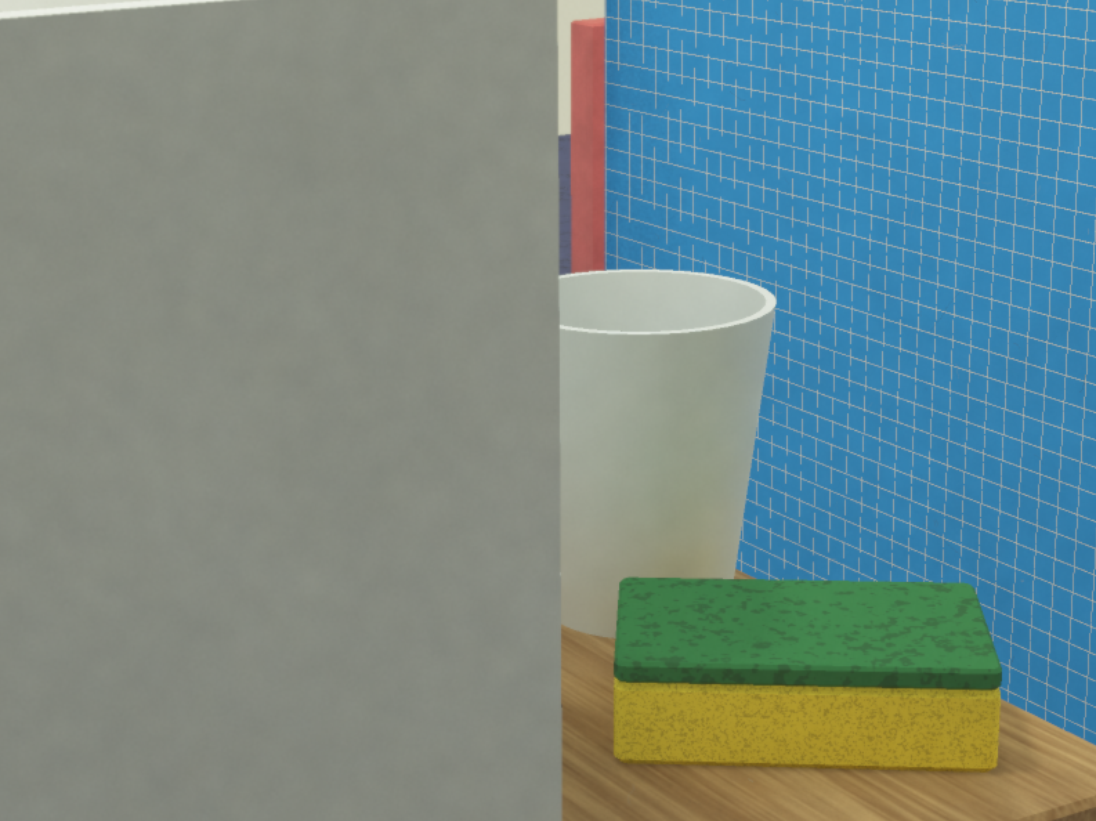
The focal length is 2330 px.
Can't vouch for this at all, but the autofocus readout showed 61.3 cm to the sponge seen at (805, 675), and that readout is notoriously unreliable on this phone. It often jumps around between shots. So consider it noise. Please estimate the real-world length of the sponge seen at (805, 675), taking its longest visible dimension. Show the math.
Distance from the camera ≈ 61.4 cm
Edges: (614, 668), (1000, 678)
Apparent size = √((1000 − 614)² + (678 − 668)²) = 386 px
Actual size = distance from the camera × apparent size / focal length = 61.4 × 386 / 2330 = 10.2 cm
